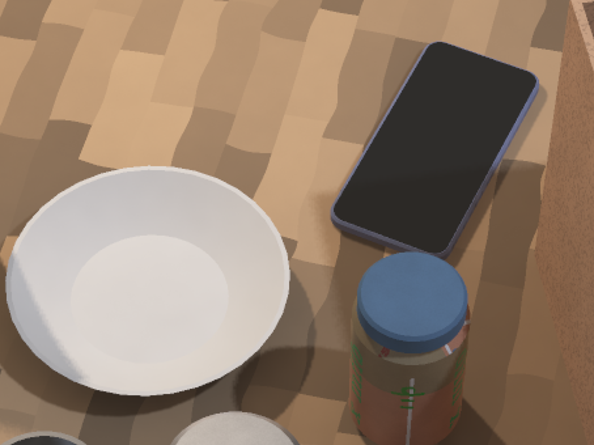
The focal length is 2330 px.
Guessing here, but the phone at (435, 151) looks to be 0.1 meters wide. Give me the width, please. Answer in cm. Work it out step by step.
Depth: about 140.5 cm
Edges: (382, 121), (490, 180)
Apparent size = sqrt((490 - 382)^2 + (180 - 121)^2) = 123 px
True size = depth * apparent size / focal length = 140.5 * 123 / 2330 = 7.4 cm
